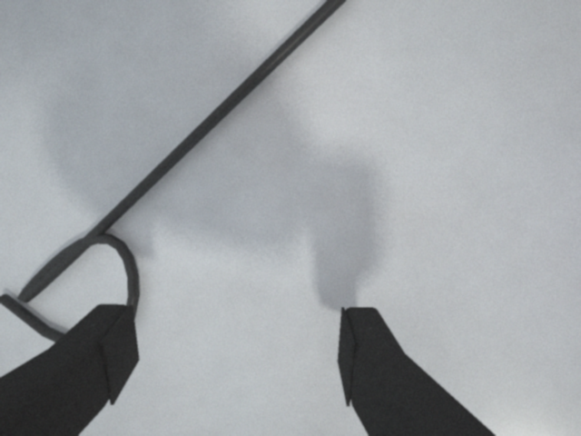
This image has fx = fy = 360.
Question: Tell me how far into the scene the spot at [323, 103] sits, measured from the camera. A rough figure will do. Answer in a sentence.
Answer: The depth is 12 cm.

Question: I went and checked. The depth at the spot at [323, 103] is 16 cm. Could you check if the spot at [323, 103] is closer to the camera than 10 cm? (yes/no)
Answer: No

